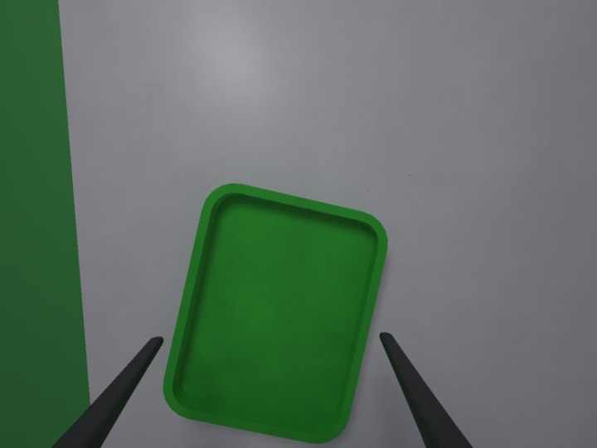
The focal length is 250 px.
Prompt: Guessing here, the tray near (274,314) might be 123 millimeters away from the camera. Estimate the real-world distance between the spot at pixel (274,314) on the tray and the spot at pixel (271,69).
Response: 164 millimeters.

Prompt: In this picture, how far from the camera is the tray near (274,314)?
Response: 163 millimeters.

